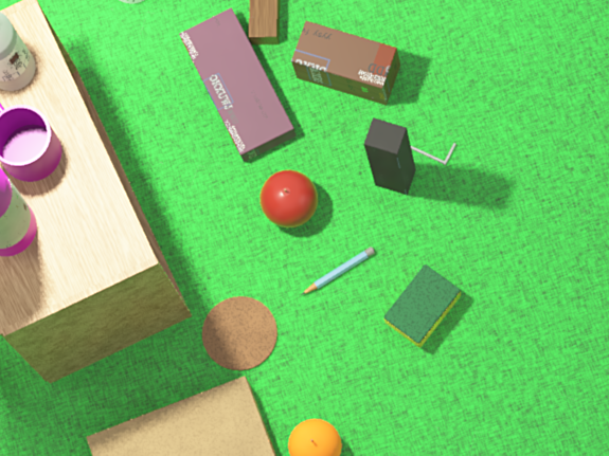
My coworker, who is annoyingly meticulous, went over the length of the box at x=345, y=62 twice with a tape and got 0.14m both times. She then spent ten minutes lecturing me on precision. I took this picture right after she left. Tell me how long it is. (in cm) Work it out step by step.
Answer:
True span = 14.0 cm, as given
So the length is 14.0 cm.
